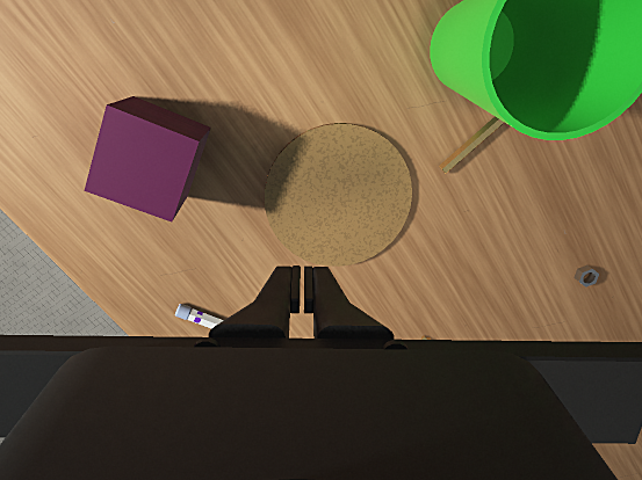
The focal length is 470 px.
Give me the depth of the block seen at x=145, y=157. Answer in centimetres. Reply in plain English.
The depth is 24.2 cm.

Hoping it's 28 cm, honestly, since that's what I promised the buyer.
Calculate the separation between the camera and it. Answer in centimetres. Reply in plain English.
It's about 24.2 cm away.

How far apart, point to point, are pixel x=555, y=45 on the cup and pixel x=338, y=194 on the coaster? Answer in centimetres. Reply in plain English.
Estimated: 14.3 cm.

